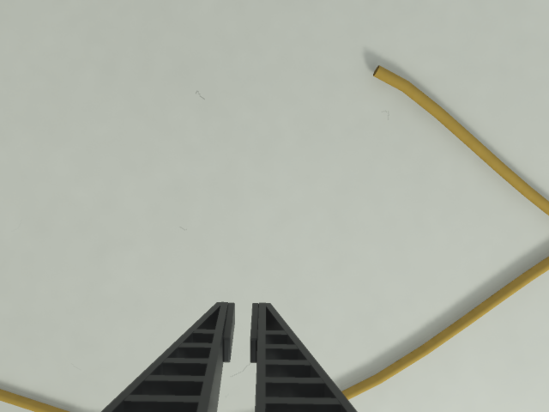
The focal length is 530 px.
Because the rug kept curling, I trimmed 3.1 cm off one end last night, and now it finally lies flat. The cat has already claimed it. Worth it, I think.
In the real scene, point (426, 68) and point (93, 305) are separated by 17.8 cm, point to point.
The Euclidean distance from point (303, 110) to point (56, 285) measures 13.5 cm.
